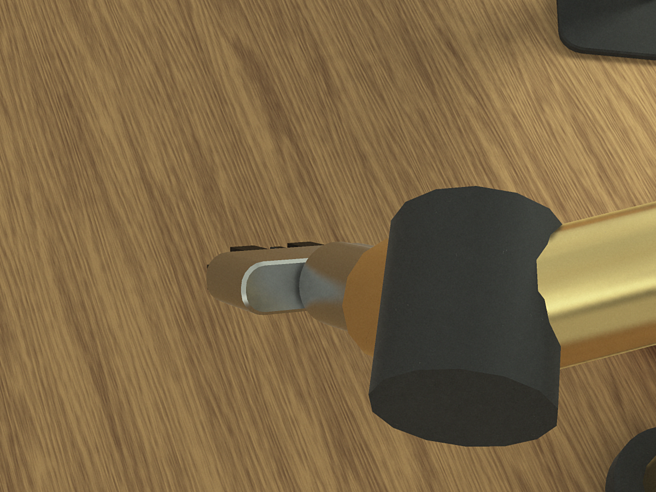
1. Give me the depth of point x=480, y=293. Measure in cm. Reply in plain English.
The camera is 57 cm from point x=480, y=293.
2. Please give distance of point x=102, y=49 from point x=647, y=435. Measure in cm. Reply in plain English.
Close to 67 cm.
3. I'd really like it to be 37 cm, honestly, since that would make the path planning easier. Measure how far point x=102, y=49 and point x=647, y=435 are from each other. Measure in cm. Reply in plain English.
Roughly 67 cm.
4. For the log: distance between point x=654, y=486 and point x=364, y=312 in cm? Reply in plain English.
It comes to 53 cm.
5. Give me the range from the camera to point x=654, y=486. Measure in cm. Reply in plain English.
Depth: 106 cm.
